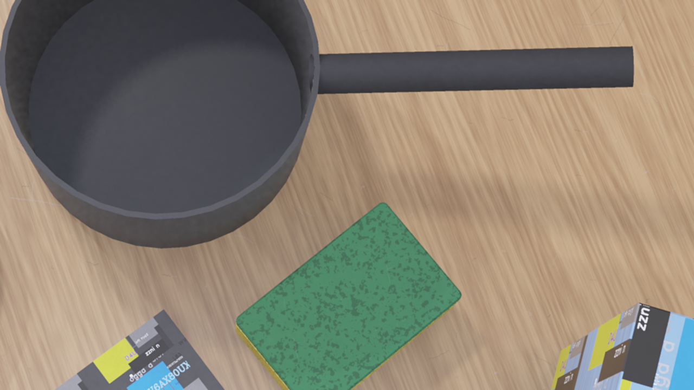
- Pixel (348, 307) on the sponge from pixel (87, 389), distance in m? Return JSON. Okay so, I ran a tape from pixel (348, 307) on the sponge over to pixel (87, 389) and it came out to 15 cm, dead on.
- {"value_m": 0.15}
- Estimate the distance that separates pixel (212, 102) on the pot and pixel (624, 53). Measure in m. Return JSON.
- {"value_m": 0.248}
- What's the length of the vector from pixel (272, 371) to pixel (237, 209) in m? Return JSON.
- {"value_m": 0.096}
